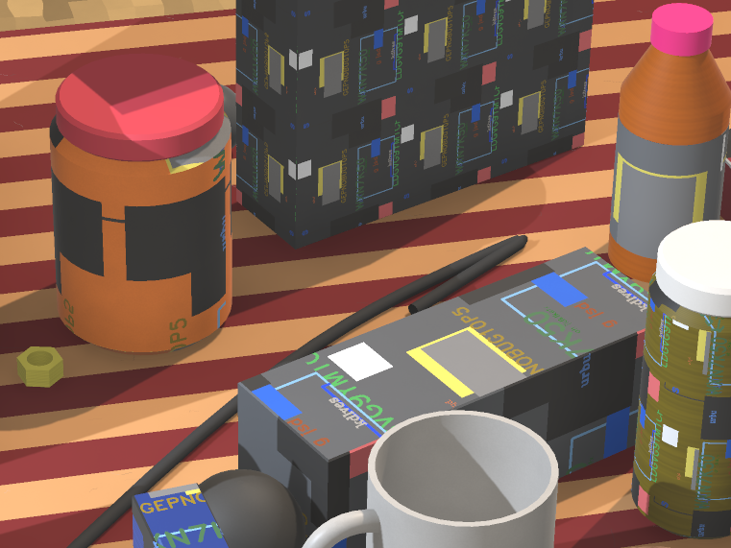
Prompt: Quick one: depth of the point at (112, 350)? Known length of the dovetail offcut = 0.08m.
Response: The camera sees the point at (112, 350) at a depth of 1.49m.

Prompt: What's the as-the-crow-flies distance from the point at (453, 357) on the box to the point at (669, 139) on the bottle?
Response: Taking depth into account, the point at (453, 357) on the box and the point at (669, 139) on the bottle are 0.2m apart.

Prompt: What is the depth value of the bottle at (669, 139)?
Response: The bottle at (669, 139) has a depth from the camera of 1.5m.

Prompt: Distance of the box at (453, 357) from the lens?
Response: The box at (453, 357) sits 1.38m from the camera.

